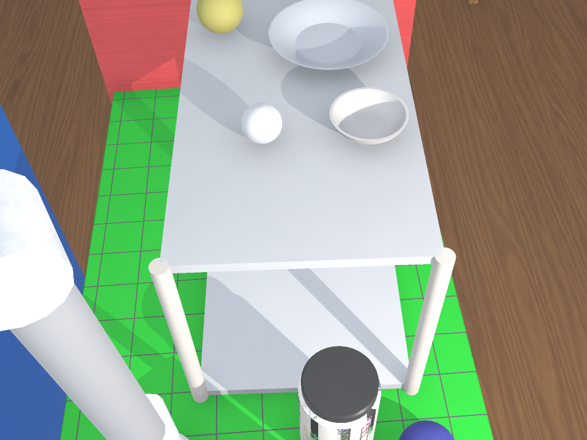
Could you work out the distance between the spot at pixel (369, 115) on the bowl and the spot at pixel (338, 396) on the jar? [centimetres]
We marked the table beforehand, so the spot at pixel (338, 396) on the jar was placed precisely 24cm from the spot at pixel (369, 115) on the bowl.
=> The stated value is 24cm.
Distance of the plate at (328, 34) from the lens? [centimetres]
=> The depth is 66cm.
